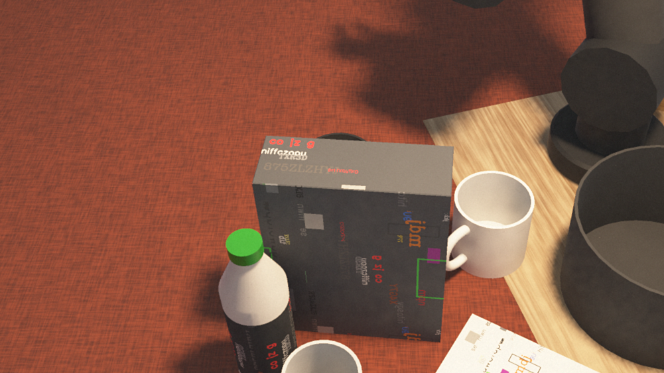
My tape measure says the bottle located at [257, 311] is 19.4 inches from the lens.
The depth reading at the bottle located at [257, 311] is 19.4 inches.
